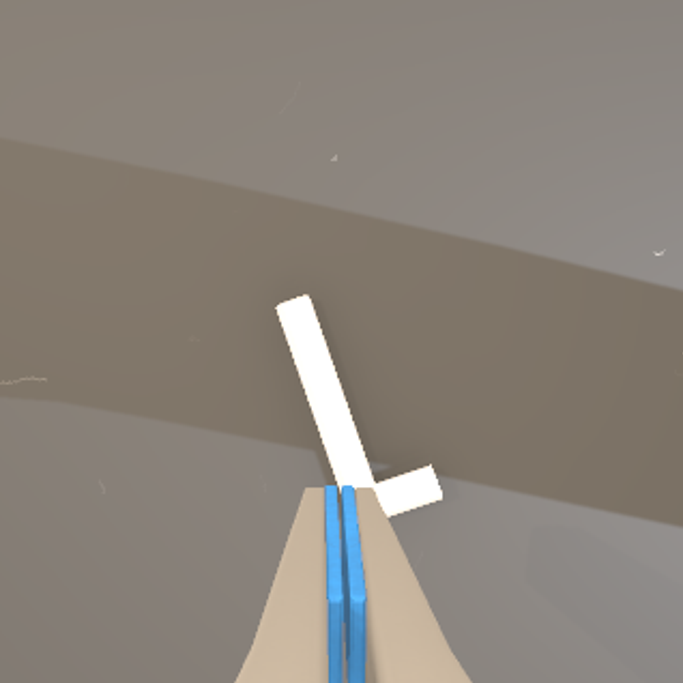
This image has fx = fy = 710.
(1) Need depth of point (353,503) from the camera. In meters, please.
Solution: about 0.115 m
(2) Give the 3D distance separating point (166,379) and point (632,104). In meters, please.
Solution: about 0.145 m
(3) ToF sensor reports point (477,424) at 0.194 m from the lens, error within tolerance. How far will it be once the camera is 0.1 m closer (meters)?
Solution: 0.094 m
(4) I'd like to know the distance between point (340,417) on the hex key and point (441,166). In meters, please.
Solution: about 0.072 m
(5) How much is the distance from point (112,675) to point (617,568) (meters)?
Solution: about 0.141 m
